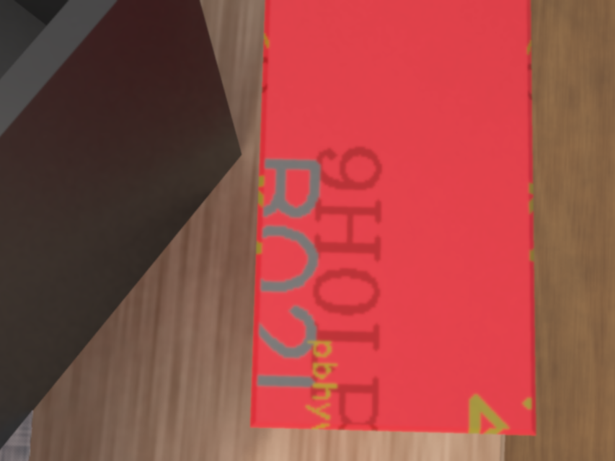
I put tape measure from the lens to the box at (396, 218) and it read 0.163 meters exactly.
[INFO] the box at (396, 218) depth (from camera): 0.163 meters
